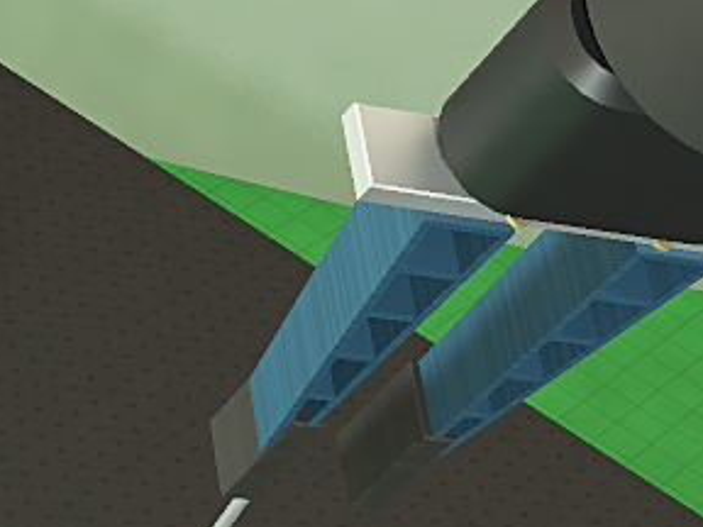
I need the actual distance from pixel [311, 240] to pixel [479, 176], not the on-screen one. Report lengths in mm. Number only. 2503
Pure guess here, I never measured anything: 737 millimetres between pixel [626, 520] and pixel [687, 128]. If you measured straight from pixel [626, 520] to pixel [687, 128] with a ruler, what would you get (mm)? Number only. 788
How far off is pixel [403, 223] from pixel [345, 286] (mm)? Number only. 32
